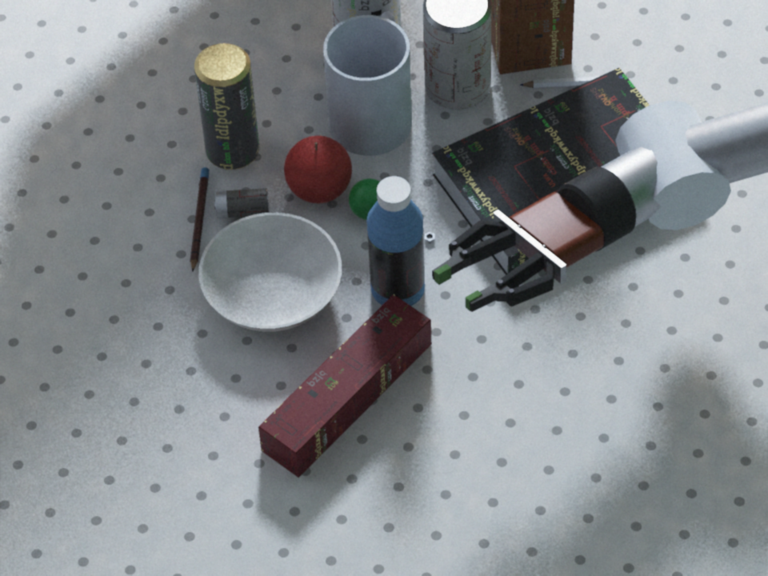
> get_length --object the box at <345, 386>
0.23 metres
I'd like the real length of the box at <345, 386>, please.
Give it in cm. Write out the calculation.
Physical span = 23.0 cm (your figure)
So the length is 23.0 cm.
